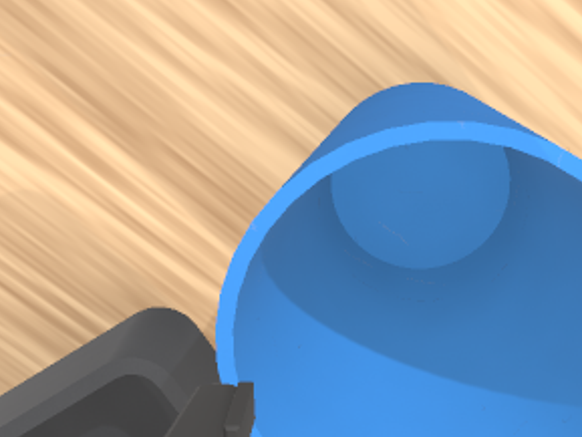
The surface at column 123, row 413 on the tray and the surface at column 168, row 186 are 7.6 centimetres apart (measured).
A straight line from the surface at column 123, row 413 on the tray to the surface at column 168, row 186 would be 7.6 centimetres long.
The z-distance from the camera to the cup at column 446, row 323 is 25.9 centimetres.
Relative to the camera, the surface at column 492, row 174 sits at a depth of 28 centimetres.
